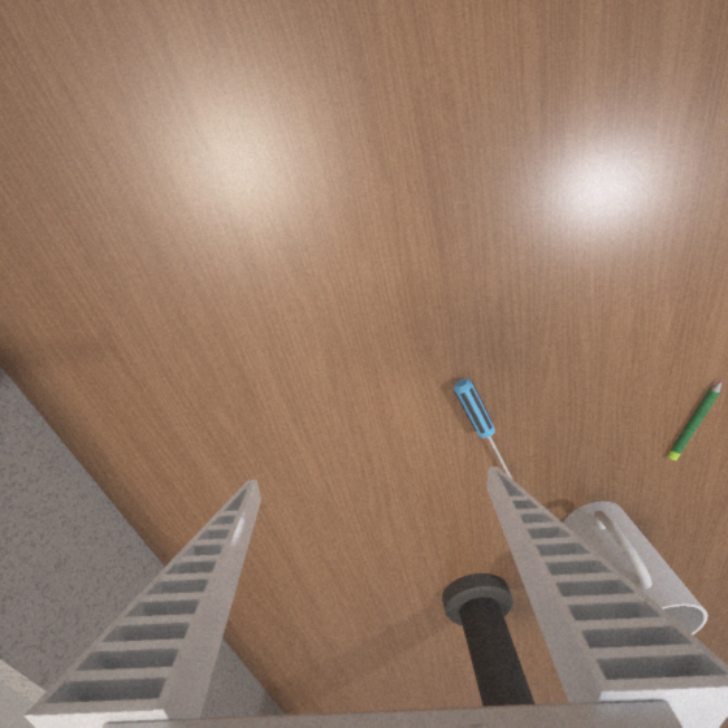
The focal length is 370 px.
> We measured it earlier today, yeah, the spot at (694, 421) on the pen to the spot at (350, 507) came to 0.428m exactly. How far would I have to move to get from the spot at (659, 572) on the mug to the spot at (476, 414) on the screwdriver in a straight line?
I get 0.276m.
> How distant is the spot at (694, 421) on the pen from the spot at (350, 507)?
Straight line: 0.428m.
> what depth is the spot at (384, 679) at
The depth is 0.701m.
